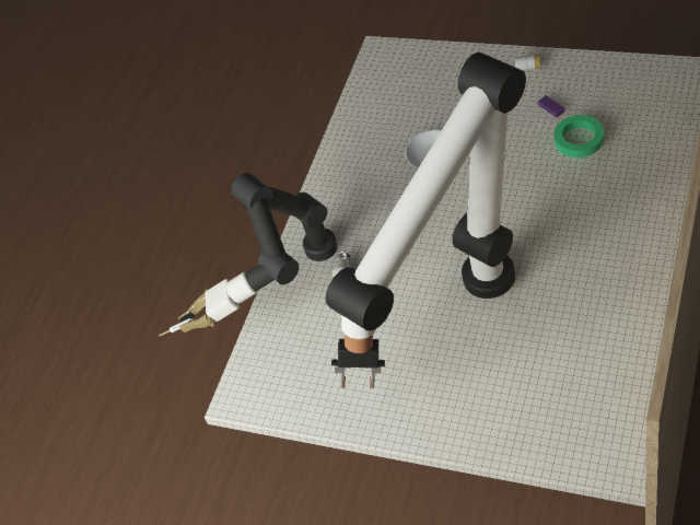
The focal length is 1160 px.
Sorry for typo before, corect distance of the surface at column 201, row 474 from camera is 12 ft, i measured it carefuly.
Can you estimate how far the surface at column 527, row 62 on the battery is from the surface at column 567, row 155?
~1.2 ft.

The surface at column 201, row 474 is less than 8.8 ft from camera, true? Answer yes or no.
No.

